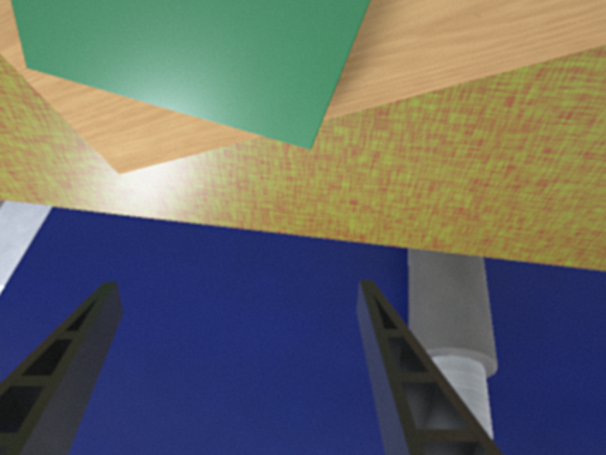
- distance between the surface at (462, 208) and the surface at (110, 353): 18.4 inches.
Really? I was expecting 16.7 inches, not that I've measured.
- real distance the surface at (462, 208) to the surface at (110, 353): 18.4 inches.
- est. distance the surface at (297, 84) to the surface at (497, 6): 4.1 inches.
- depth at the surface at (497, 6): 9.2 inches.
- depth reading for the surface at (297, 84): 9.8 inches.
